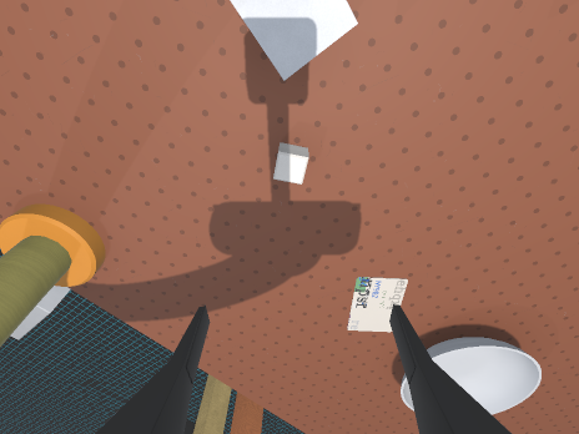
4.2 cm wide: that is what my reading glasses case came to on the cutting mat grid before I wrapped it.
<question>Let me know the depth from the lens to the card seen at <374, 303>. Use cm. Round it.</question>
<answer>~35 cm.</answer>
